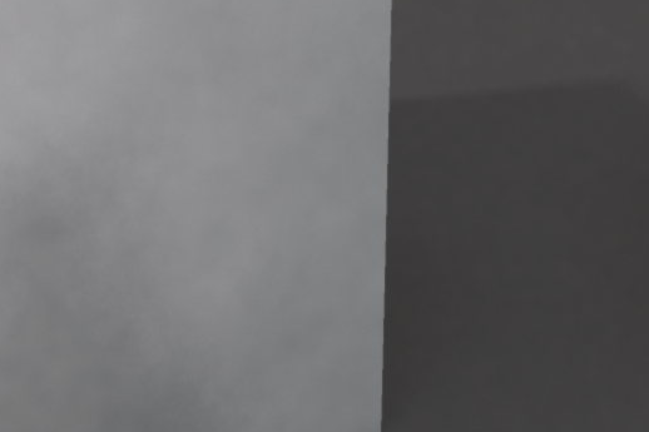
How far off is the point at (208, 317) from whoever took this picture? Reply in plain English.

The depth is 1.43 m.

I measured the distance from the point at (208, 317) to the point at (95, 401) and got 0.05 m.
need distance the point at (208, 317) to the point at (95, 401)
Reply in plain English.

0.05 m

